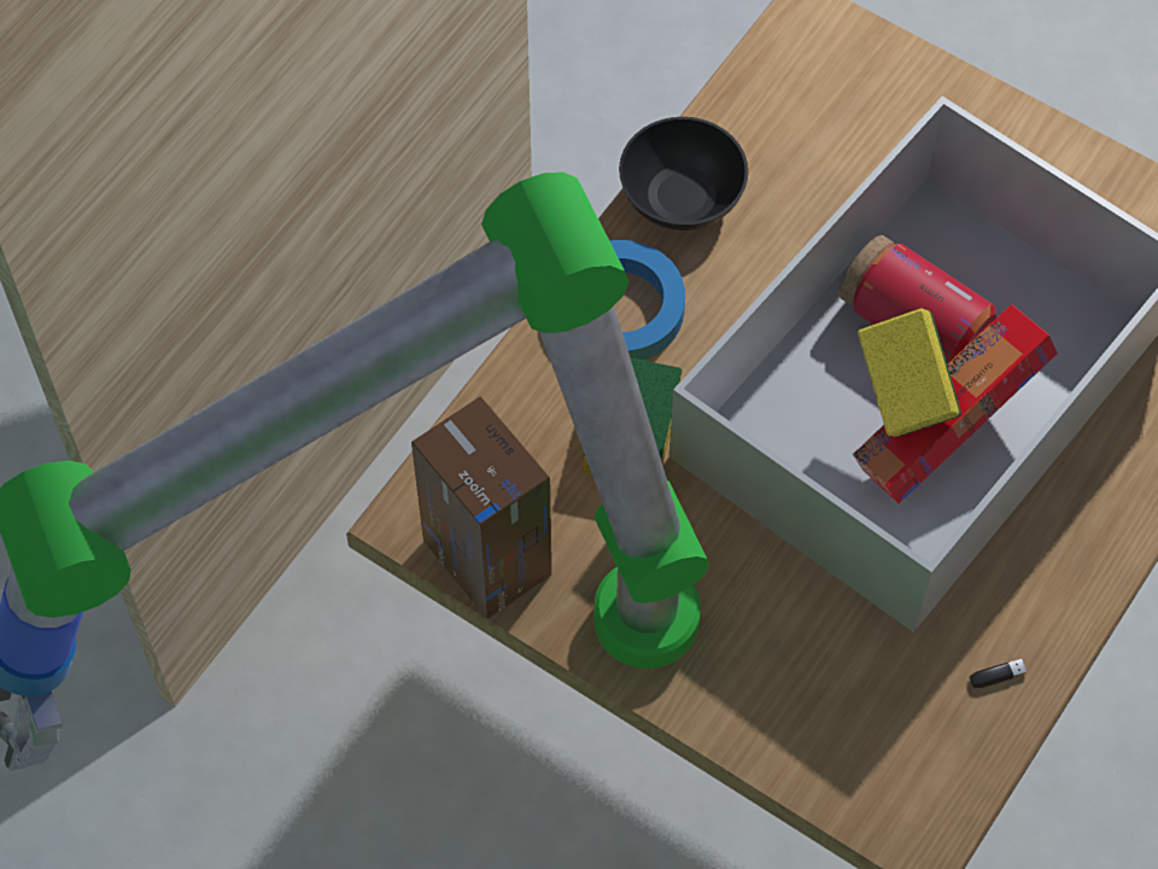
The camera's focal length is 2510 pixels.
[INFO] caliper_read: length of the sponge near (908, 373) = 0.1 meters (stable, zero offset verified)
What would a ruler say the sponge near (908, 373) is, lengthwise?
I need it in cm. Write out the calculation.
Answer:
Actual size = 10.0 cm (as stated)
Answer: 10.0 cm
